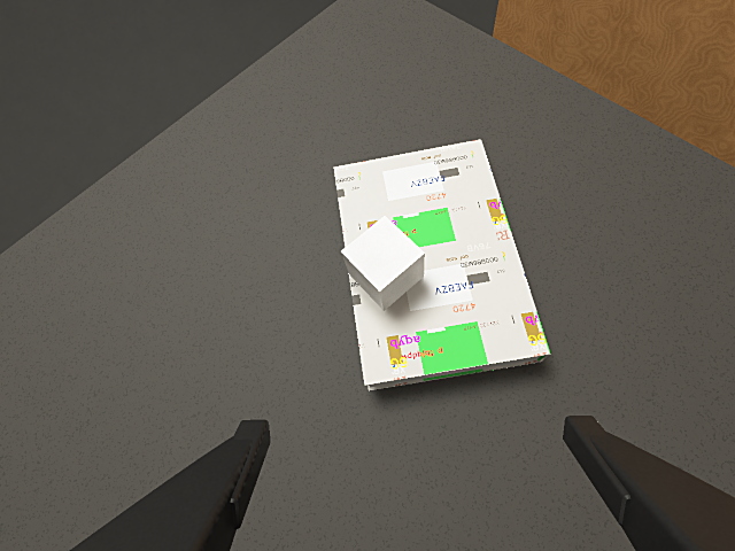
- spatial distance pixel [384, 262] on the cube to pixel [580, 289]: 6.1 in
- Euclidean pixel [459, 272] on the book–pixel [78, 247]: 13 in
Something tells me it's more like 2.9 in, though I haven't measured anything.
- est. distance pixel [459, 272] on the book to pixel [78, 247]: 13 in
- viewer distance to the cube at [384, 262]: 10.8 in
